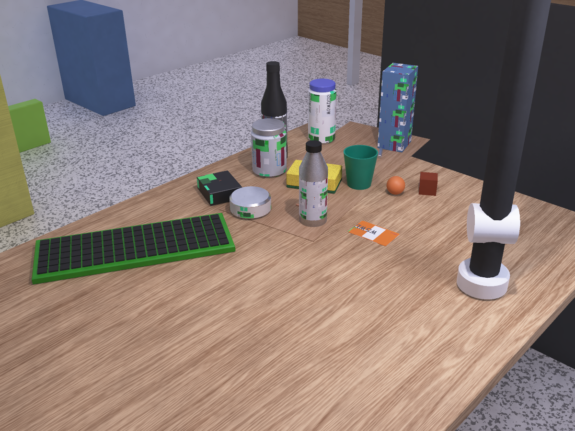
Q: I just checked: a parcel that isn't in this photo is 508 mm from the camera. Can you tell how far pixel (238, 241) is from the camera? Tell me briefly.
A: 1215 mm or so.
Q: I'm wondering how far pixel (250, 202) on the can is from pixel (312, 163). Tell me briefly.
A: Roughly 161 mm in a straight line.
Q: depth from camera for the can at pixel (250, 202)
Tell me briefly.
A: Depth: 1271 mm.
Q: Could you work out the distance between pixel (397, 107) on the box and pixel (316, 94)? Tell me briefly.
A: Close to 197 mm.
